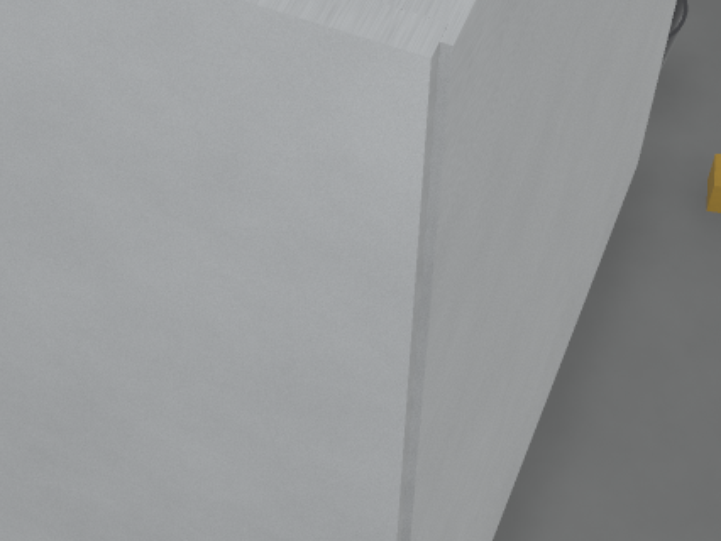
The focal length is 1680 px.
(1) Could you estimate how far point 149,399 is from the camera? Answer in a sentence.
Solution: The z-distance from the camera to point 149,399 is 625 millimeters.
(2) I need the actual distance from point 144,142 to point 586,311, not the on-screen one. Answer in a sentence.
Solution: Point 144,142 and point 586,311 are 675 millimeters apart.
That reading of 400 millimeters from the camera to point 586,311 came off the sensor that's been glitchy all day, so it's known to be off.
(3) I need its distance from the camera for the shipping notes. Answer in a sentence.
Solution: The camera is separated from point 586,311 by 1130 millimeters.
